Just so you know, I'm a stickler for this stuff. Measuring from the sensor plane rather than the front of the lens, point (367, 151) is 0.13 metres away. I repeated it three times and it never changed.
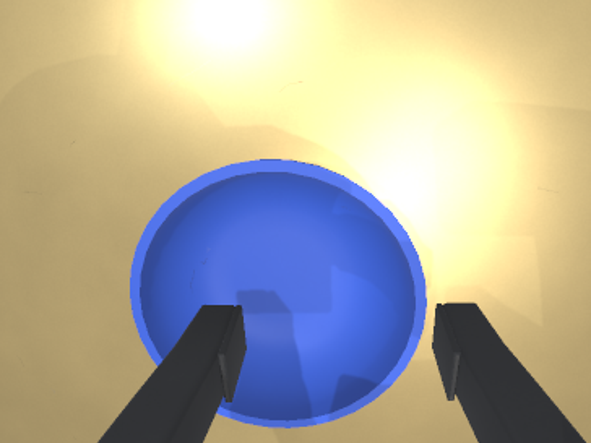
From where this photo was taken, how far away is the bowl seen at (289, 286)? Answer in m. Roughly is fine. 0.14 metres.
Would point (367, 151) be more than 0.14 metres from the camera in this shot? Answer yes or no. No.
